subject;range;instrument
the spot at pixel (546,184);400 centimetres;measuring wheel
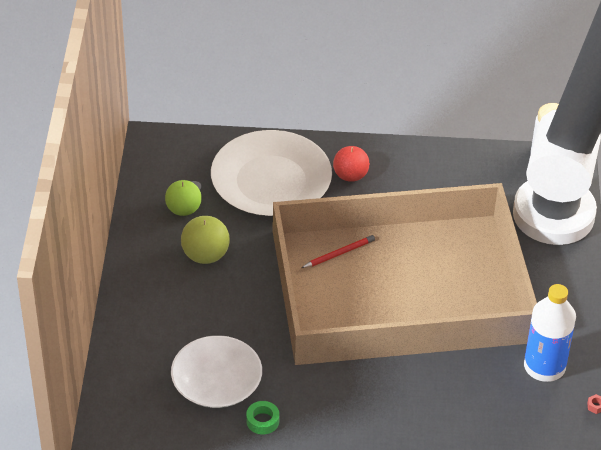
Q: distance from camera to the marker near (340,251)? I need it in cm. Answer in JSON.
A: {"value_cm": 406}
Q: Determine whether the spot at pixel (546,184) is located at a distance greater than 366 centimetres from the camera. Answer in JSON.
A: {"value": true}
